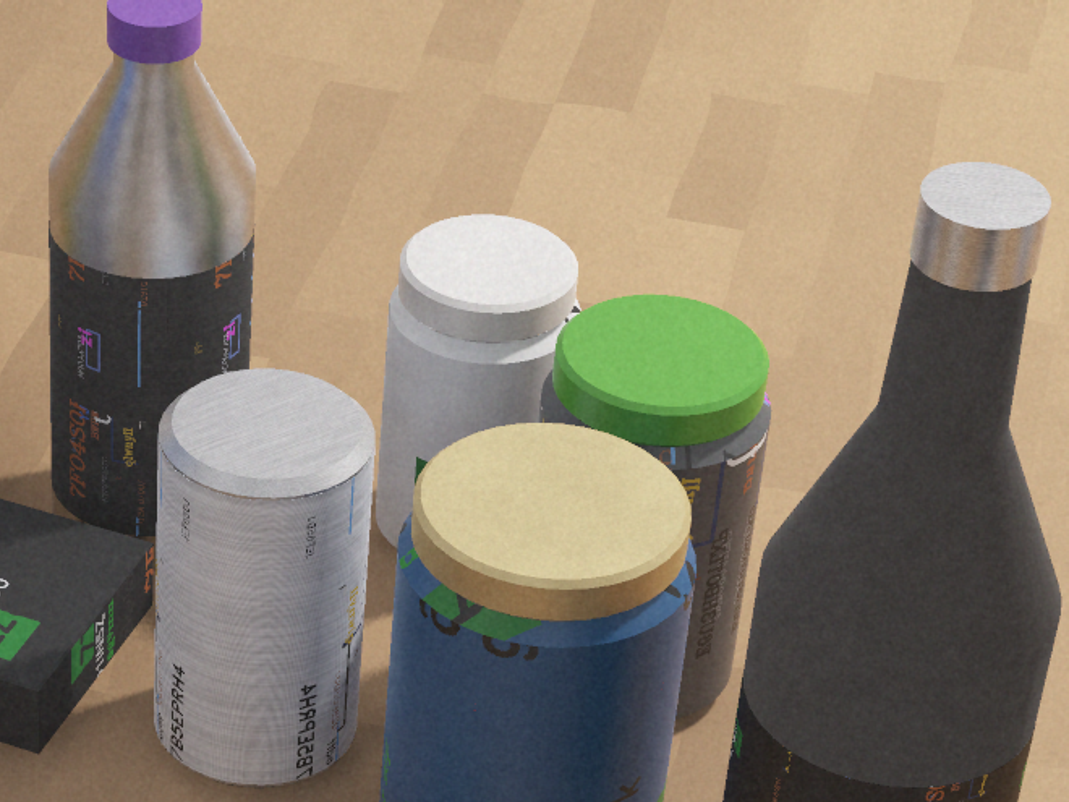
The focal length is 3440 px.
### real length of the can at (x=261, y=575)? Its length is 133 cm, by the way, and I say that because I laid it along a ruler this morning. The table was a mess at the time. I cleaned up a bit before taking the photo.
Roughly 133mm. The 133 cm figure must have the wrong number or unit.

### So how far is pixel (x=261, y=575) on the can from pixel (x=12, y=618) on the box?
113mm.

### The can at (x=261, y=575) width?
64mm.

